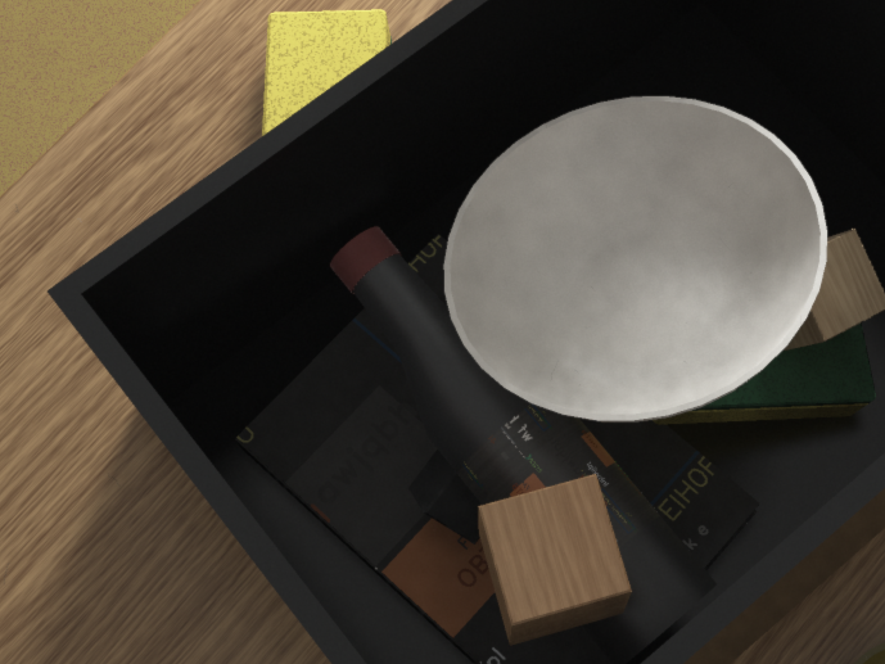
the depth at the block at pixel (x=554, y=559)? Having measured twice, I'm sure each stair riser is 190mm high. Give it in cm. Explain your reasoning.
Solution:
Physical size ≈ 5.4 cm
Edges: (491, 576), (616, 541)
Size in the image = √((616 − 491)² + (576 − 541)²) = 130 px
Focal length ≈ 1760 px
Distance from the camera = focal length × physical size ÷ size in the image = 1760 × 5.4 ÷ 130 = 73.1 cm
